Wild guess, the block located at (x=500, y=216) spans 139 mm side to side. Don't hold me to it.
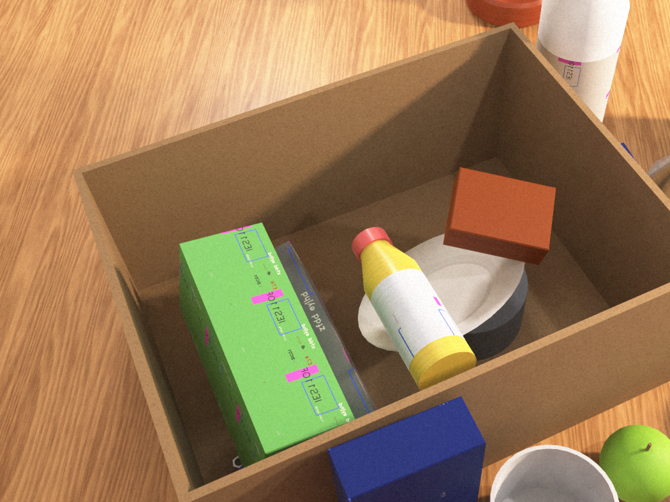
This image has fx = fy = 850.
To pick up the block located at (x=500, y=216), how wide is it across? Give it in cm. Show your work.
Distance ≈ 64.8 cm
Endpoints: (450, 205), (551, 227)
Apparent span = √((551 − 450)² + (227 − 205)²) = 103 px
Real span = distance × apparent span / focal length = 64.8 × 103 / 850 = 7.9 cm
